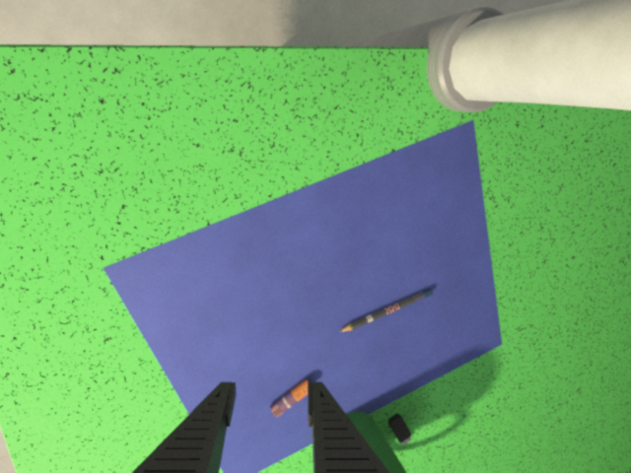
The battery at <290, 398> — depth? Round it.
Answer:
44 centimetres
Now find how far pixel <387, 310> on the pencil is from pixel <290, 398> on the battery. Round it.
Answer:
14 centimetres
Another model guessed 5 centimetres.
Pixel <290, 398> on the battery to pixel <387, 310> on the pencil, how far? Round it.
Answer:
14 centimetres
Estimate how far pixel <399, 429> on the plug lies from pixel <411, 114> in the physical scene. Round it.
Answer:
38 centimetres
